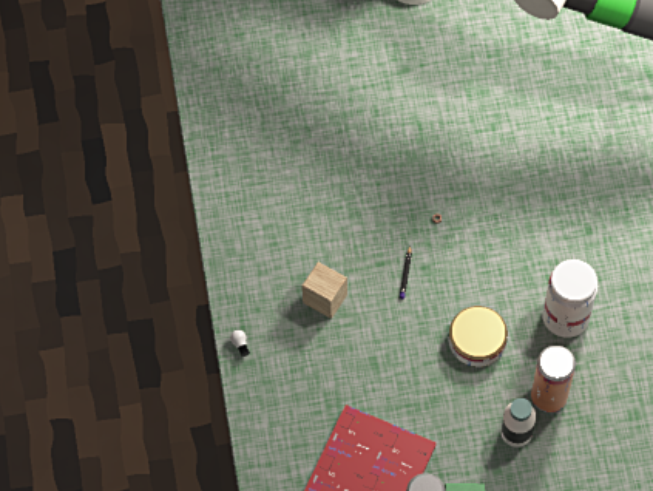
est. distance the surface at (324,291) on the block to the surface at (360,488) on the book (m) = 0.3
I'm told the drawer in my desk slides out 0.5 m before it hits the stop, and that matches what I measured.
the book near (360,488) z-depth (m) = 2.9
